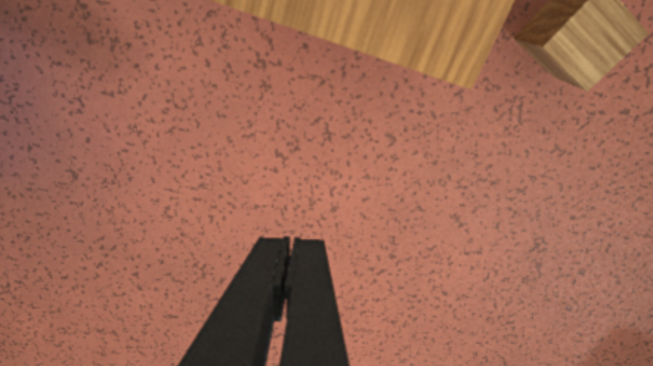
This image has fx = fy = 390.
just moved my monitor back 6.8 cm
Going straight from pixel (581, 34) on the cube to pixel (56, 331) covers 21.1 cm.
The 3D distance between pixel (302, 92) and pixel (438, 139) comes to 4.5 cm.
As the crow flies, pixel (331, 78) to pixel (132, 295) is 11.5 cm.
